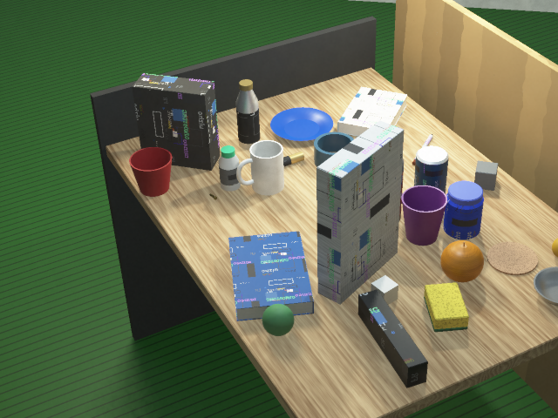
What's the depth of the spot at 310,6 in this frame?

About 13.9 ft

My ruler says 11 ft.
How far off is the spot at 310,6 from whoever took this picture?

11 ft

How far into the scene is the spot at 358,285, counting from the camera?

About 4.7 ft

